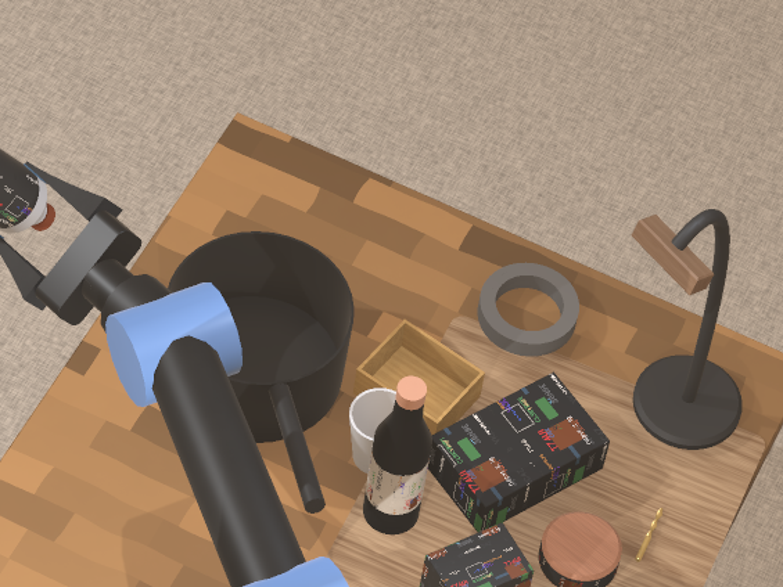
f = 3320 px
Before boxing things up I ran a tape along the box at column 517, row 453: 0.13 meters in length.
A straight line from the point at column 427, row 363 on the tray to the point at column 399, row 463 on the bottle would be 0.2 meters long.
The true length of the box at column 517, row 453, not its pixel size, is 0.13 meters.
